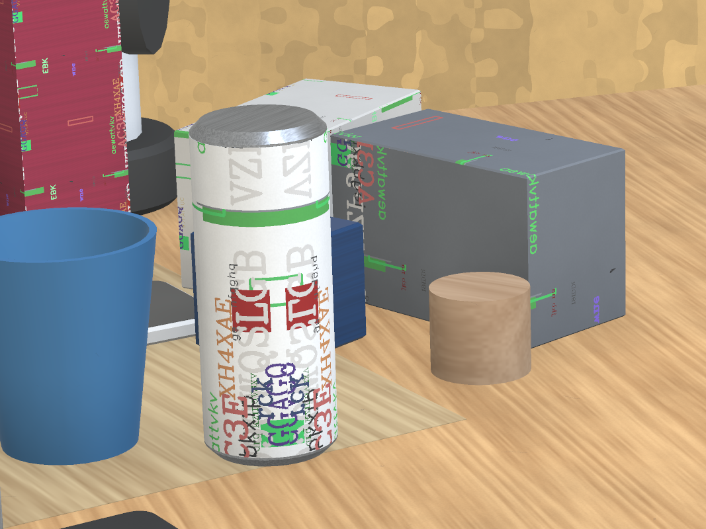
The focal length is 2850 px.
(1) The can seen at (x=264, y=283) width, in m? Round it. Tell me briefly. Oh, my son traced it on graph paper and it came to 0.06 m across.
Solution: 0.06 m
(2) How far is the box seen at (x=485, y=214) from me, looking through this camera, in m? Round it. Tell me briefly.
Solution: 1.42 m.
